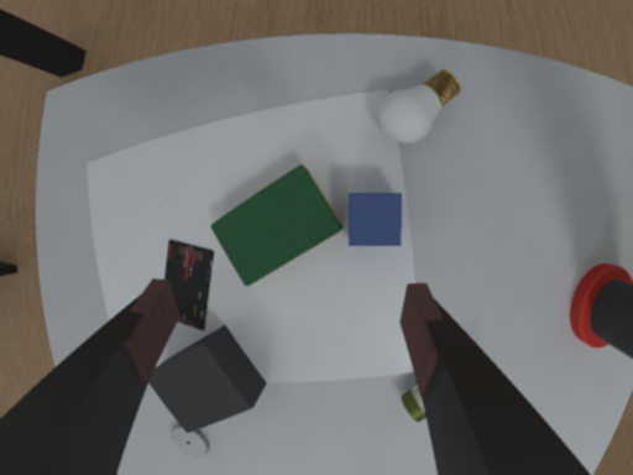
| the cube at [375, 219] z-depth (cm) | 23.7 |
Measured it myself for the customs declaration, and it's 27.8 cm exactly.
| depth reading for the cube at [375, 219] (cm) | 27.8 |
